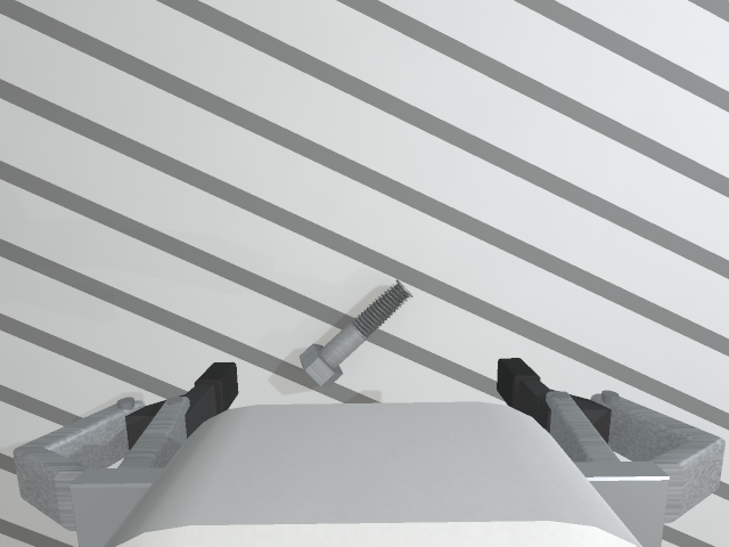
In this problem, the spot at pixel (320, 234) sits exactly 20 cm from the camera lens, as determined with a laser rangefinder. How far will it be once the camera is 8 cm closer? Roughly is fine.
12 cm

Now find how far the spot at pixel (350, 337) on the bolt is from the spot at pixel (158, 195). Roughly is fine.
12 cm

